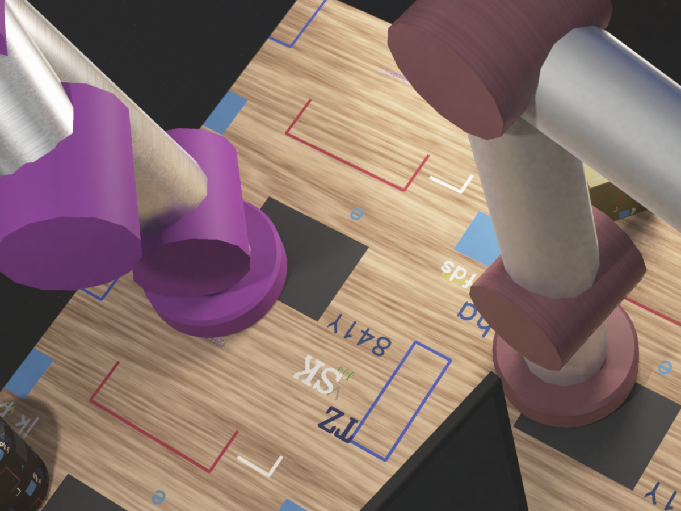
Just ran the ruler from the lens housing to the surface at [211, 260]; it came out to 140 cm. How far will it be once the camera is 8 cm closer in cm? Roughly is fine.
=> 132
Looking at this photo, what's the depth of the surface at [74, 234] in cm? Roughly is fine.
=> 112
